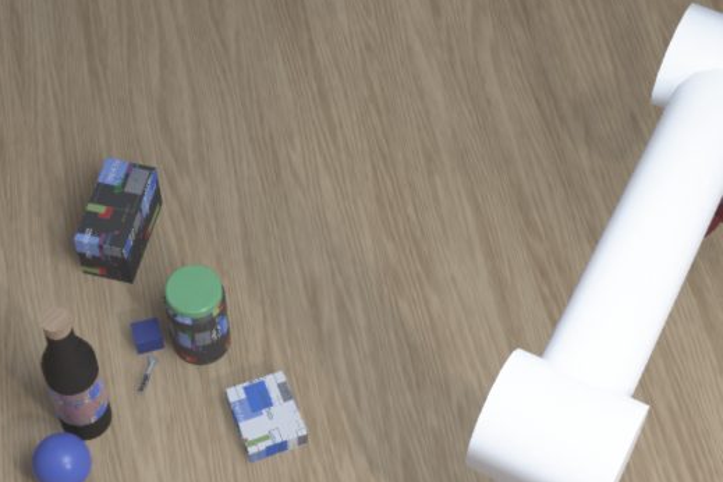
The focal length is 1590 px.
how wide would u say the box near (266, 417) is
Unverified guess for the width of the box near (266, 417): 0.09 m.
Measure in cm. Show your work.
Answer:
Distance ≈ 179.7 cm
Endpoints: (237, 426), (295, 406)
Apparent span = √((295 − 237)² + (426 − 406)²) = 61 px
Physical span = distance × apparent span ÷ focal length = 179.7 × 61 ÷ 1590 = 6.9 cm
